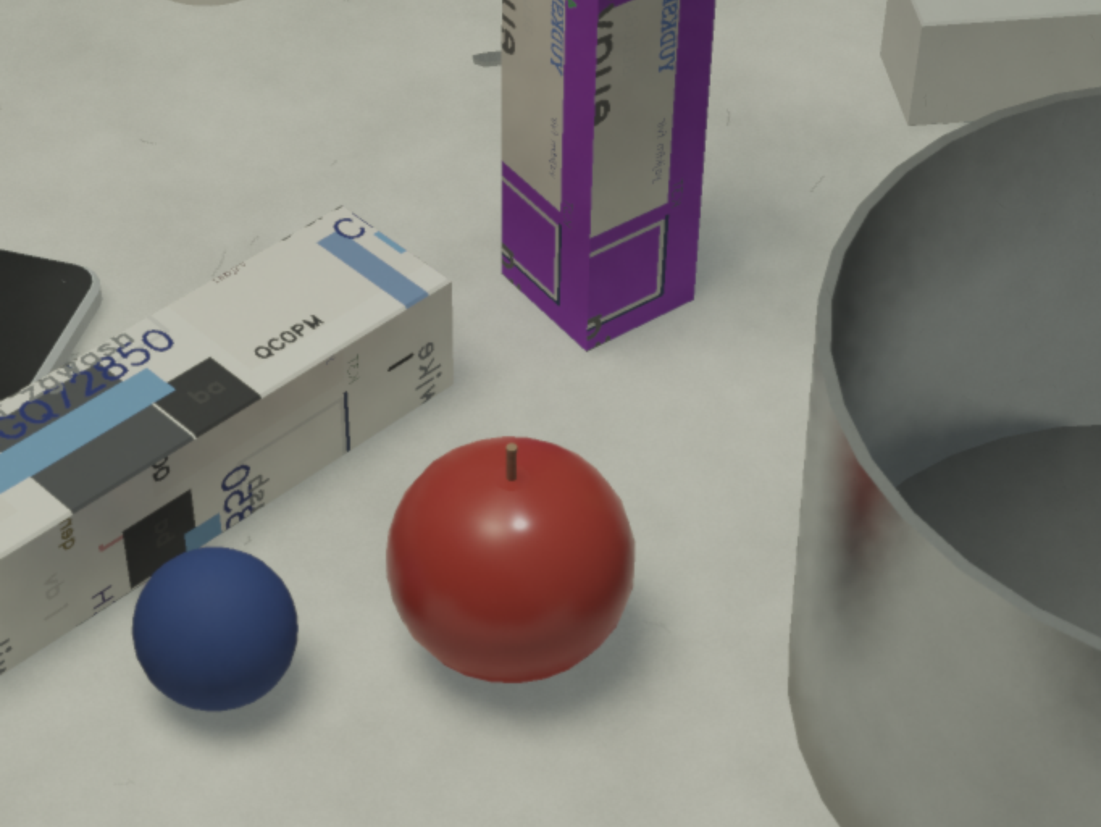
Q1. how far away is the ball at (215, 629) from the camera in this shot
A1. Somewhere near 23.8 inches.

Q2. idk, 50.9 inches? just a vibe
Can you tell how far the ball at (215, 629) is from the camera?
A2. 23.8 inches from the camera.

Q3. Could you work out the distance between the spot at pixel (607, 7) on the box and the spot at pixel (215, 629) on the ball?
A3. About 7.2 inches.

